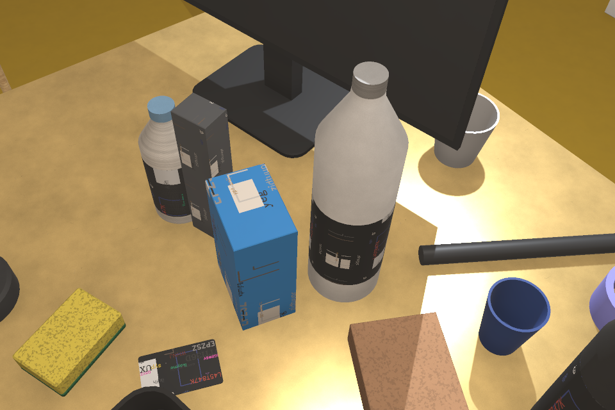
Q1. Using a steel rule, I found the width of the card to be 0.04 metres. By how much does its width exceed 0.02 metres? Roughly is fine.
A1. 0.02 metres

